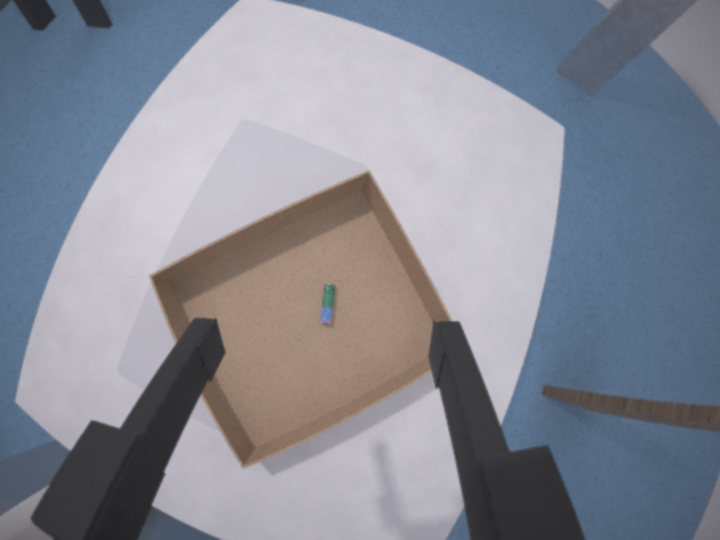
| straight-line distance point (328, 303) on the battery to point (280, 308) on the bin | 2.5in |
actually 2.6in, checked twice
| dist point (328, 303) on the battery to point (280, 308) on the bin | 2.6in |
